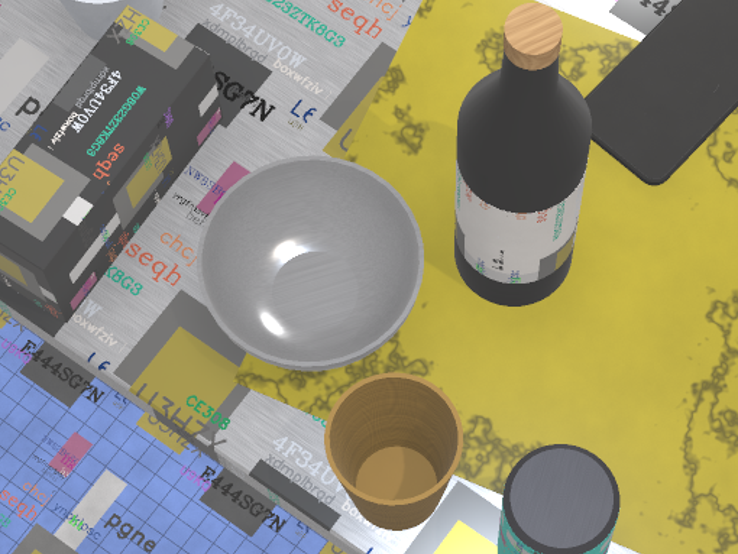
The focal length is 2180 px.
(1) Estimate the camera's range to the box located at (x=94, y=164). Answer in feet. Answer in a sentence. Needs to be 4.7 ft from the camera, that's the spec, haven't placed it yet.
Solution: In camera coordinates, the box located at (x=94, y=164) has a depth of 4.4 ft.
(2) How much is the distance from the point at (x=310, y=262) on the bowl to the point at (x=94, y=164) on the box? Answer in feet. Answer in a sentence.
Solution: As the crow flies, the point at (x=310, y=262) on the bowl to the point at (x=94, y=164) on the box is 0.5 ft.
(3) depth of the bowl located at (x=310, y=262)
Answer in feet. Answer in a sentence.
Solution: The bowl located at (x=310, y=262) is at a depth of 4.6 ft.
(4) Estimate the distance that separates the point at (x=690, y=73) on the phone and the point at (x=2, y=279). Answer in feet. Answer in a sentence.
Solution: Measured point to point, the point at (x=690, y=73) on the phone and the point at (x=2, y=279) are 1.5 ft apart.
